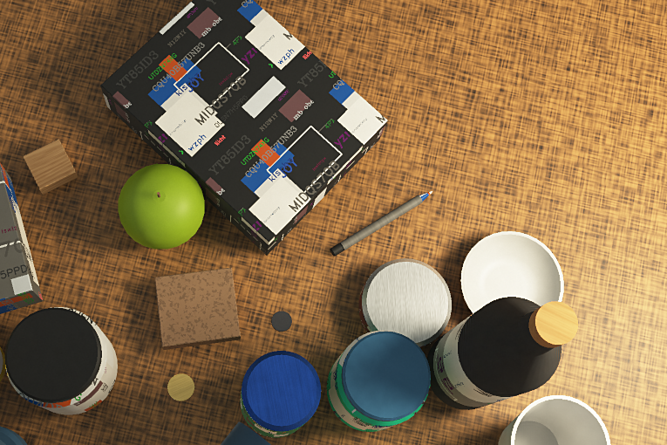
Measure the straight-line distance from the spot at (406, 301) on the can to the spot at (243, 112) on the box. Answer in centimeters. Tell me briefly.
Just about 23.4 centimeters.
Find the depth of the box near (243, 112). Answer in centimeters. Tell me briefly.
101.8 centimeters or so.
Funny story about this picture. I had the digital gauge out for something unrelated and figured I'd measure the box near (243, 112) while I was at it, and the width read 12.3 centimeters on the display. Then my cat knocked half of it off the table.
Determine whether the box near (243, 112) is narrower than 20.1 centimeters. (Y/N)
Y.
